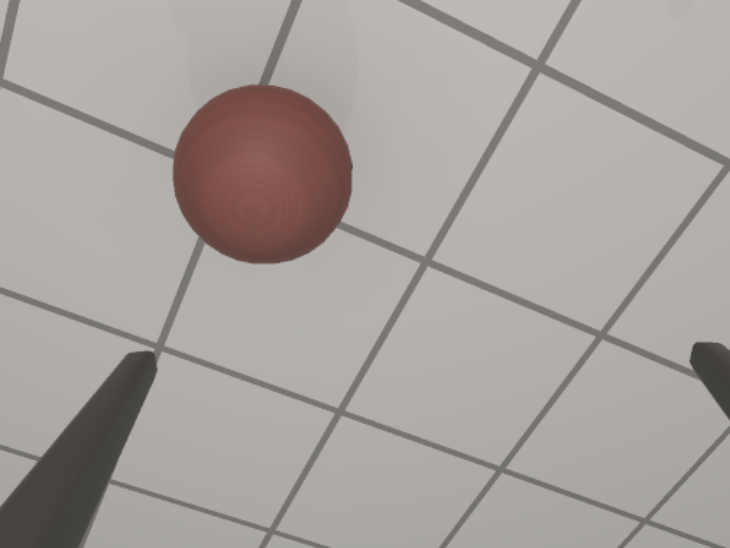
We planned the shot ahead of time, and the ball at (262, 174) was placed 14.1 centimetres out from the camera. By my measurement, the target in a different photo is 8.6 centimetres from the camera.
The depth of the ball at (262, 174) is 14.1 centimetres.
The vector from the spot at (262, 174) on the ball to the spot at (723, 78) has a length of 12.2 centimetres.
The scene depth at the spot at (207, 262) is 19.7 centimetres.
